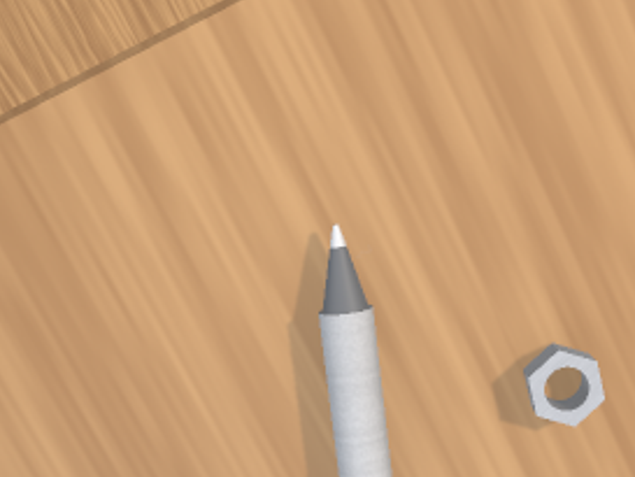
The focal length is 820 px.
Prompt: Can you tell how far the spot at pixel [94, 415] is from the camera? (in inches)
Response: 6.3 inches.

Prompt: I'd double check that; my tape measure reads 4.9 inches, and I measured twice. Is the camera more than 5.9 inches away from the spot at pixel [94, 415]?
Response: No.

